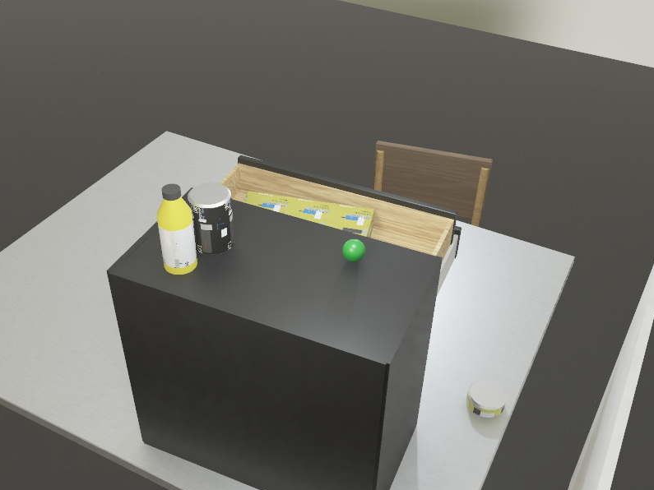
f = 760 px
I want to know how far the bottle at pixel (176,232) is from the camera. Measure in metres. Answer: 1.24m
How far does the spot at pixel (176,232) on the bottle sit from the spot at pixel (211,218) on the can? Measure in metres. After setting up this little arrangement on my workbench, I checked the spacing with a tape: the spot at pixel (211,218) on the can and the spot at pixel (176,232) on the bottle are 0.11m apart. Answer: 0.11m
